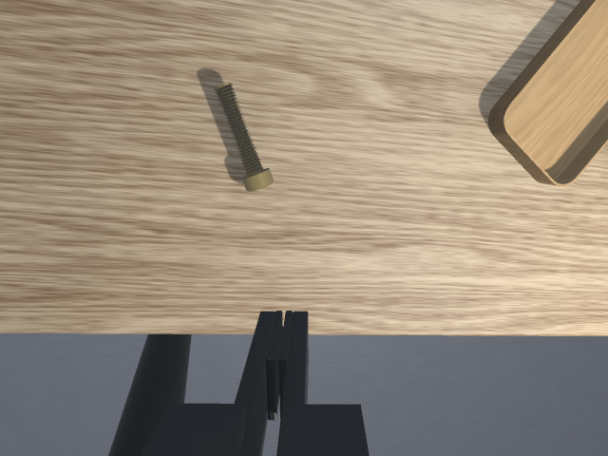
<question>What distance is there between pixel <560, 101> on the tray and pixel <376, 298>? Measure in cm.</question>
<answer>26 centimeters.</answer>
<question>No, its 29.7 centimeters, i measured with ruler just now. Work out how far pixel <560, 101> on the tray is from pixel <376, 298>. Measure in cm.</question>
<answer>29.7 centimeters.</answer>
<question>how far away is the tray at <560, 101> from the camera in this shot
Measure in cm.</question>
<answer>47.6 centimeters.</answer>
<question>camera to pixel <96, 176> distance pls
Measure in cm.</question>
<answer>40 centimeters.</answer>
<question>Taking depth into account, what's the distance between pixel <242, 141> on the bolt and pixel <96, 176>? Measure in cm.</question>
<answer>13.9 centimeters.</answer>
